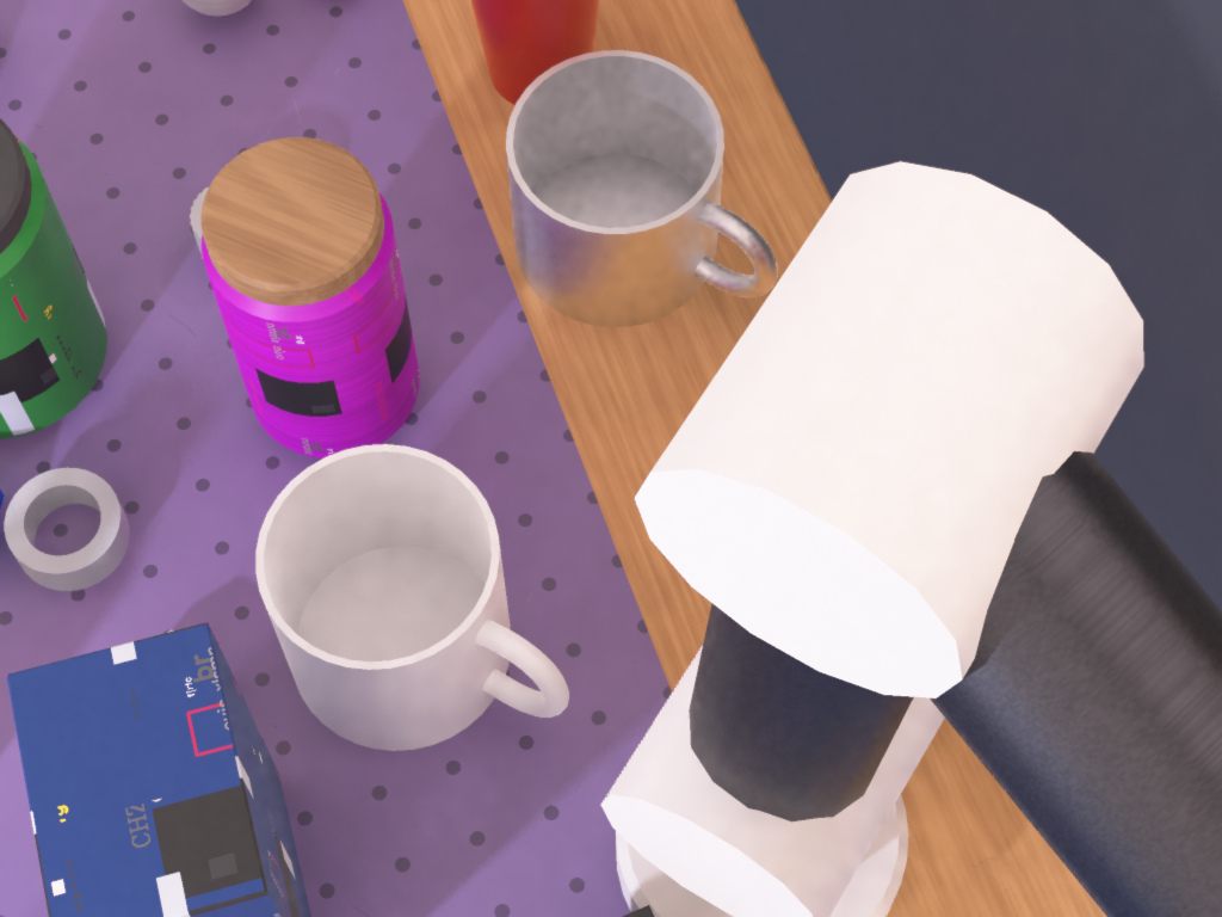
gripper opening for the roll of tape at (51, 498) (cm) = 4.7
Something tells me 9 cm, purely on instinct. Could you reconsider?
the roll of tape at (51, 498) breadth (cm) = 4.7
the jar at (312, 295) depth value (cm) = 83
